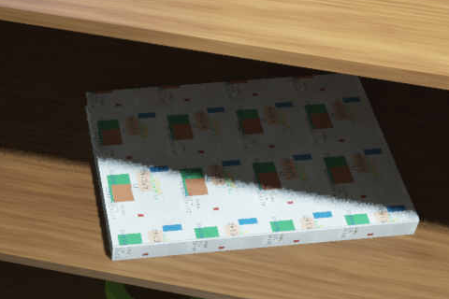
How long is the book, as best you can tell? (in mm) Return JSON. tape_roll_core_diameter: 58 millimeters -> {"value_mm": 227}
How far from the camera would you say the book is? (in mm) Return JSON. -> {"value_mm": 782}
